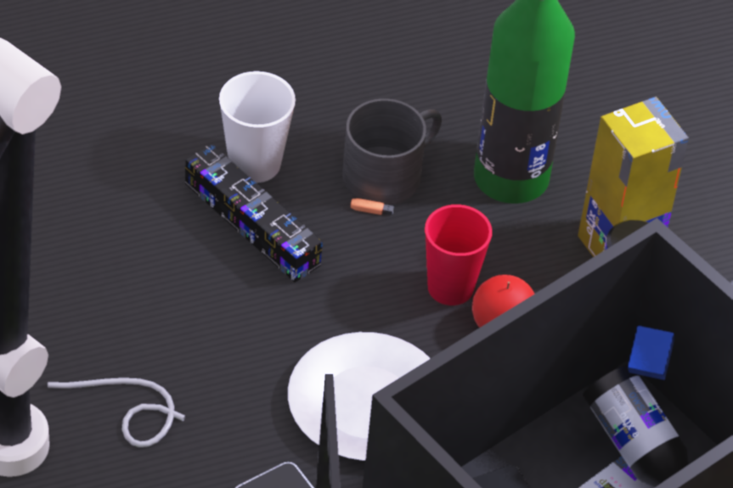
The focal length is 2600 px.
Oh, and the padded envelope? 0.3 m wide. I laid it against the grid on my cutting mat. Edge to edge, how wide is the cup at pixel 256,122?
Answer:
0.07 m
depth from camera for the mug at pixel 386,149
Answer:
3.02 m
